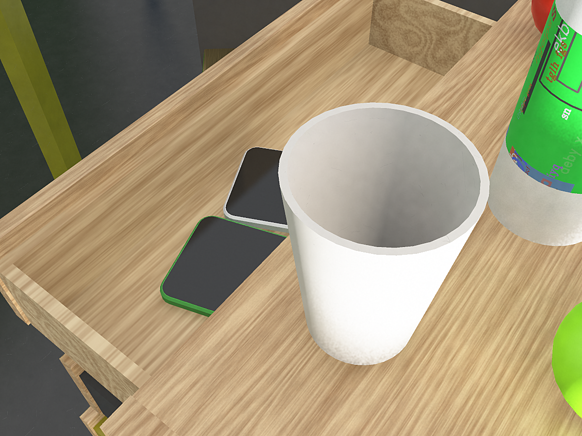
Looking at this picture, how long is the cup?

9.9cm.

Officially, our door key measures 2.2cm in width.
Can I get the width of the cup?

6.8cm.

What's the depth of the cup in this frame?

26.5cm.

